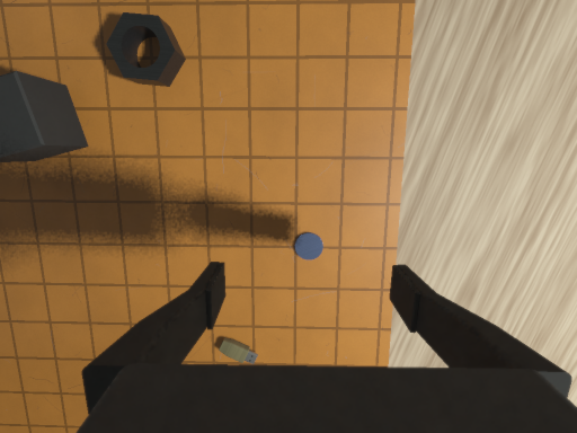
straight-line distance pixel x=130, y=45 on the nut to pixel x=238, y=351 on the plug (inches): 7.7
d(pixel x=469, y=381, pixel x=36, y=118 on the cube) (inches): 8.1
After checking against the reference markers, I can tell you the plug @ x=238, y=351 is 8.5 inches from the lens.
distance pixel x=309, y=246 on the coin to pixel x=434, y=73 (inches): 5
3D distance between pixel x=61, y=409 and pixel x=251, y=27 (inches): 11.6
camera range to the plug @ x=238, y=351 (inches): 8.5
